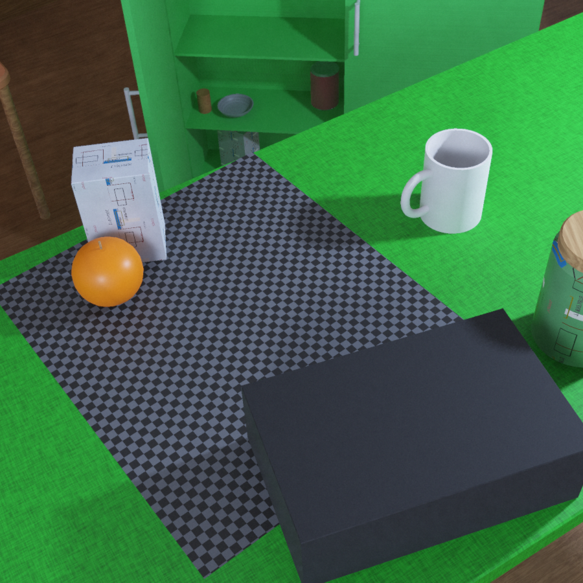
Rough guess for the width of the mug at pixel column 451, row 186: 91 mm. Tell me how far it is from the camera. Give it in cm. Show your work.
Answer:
True span ≈ 8.1 cm
Opposite edges: (415, 174), (486, 186)
Span in pixels = sqrt((486 - 415)^2 + (186 - 174)^2) = 72 px
Focal length ≈ 860 px
Depth = focal length * true span / span in pixels = 860 * 8.1 / 72 = 96.8 cm
